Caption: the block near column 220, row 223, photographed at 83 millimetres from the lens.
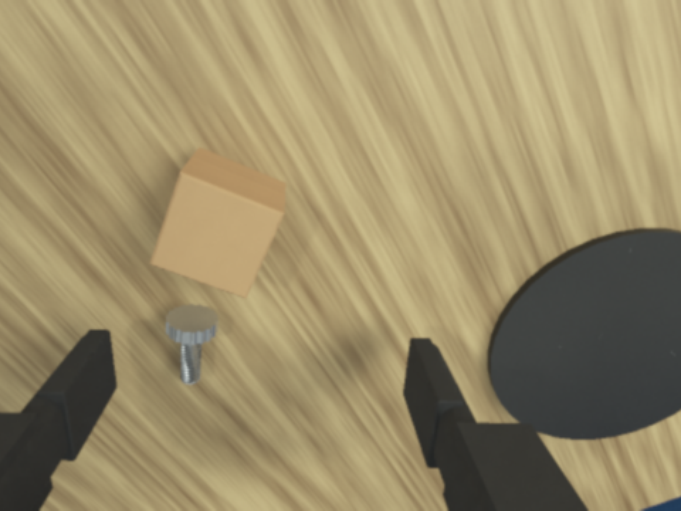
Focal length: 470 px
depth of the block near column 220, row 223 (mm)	83
